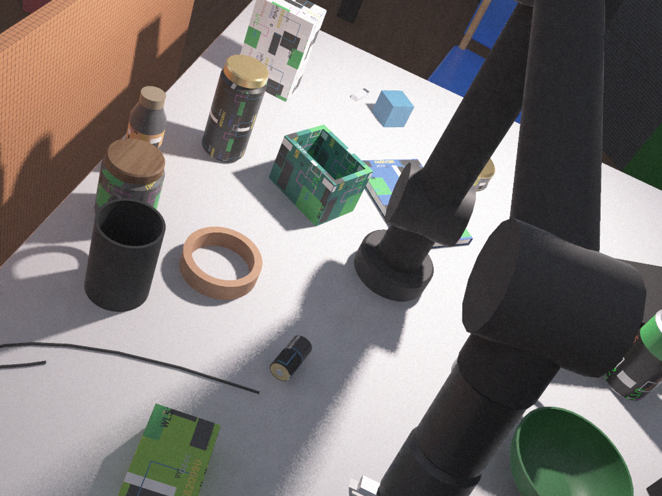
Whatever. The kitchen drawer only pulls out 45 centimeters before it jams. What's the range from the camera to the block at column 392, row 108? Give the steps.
Actual span ≈ 6.1 cm
Opposite edges: (376, 100), (408, 116)
Apparent span = √((408 − 376)² + (116 − 100)²) = 36 px
Focal length ≈ 710 px
Distance from the camera = focal length × actual span / apparent span = 710 × 6.1 / 36 = 120.3 cm
